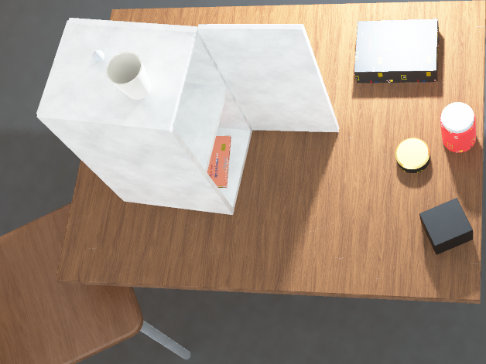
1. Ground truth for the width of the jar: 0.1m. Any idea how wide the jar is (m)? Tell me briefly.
From what you told me, 0.1m.
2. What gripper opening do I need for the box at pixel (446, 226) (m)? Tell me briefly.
0.12m wide.
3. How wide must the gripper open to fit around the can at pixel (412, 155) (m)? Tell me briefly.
0.1m
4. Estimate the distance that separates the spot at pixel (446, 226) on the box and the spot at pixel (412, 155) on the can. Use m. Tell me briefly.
Straight line: 0.27m.
